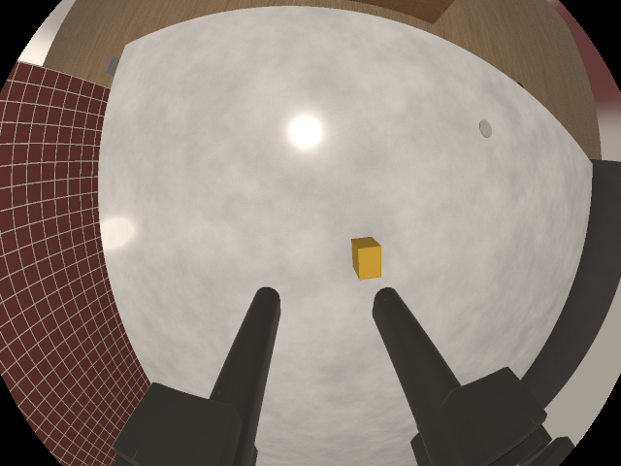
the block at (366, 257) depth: 0.16 meters
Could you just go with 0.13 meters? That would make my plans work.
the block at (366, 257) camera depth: 0.16 meters
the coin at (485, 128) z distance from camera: 0.16 meters
